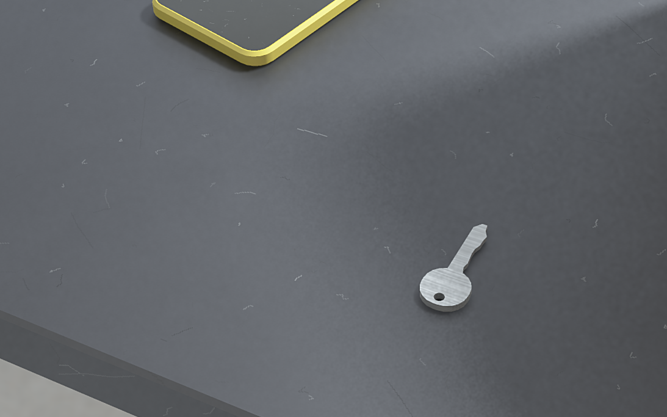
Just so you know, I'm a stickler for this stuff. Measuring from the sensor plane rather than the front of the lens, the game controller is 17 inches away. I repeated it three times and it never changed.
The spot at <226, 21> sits 25 inches from the camera.
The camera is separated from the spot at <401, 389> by 19 inches.
